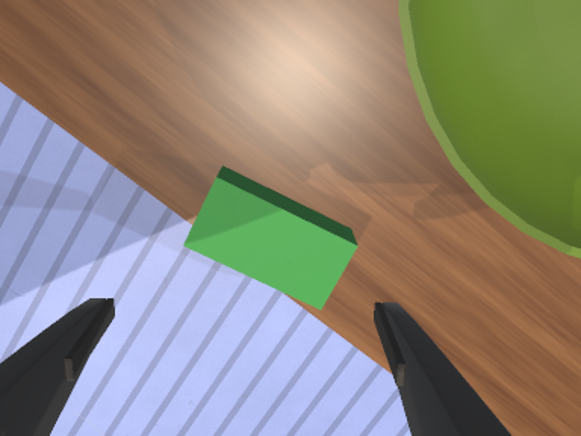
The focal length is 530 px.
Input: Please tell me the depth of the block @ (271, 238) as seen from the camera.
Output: 19.5 cm
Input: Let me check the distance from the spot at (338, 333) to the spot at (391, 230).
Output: 5 cm
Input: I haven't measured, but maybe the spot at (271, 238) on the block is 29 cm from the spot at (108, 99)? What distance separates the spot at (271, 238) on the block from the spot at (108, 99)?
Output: 8.1 cm
